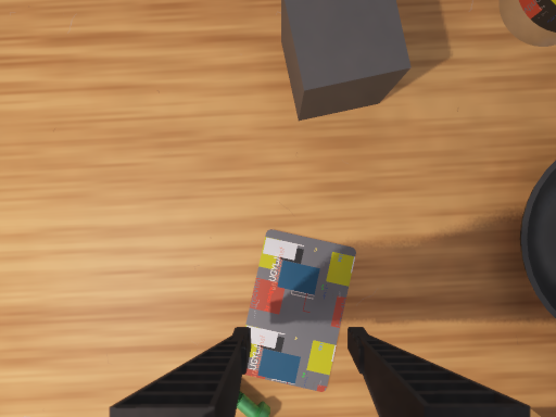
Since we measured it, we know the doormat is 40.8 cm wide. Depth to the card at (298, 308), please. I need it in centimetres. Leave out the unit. 19.6
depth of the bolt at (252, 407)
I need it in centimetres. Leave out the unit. 18.6
